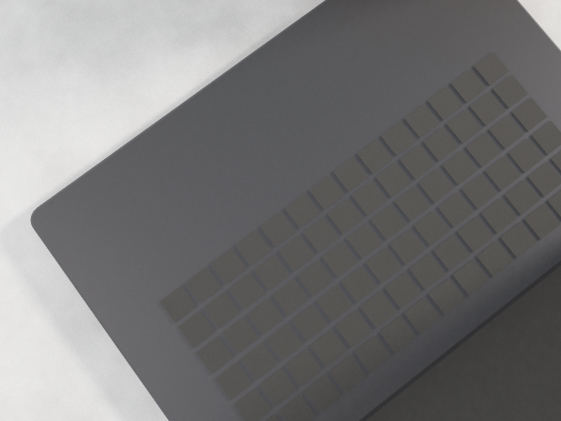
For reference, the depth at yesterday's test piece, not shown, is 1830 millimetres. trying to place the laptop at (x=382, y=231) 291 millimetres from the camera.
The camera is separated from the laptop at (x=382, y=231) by 399 millimetres.
